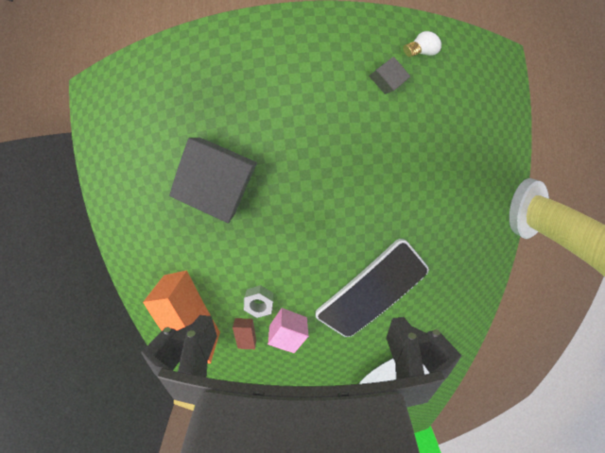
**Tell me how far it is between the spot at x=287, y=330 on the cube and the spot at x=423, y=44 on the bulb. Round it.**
13 in

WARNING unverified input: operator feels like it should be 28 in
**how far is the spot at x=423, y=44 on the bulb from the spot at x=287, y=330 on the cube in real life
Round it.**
13 in

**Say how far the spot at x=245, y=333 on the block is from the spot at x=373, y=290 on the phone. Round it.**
7 in

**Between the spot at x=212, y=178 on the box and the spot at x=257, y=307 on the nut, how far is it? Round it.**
6 in

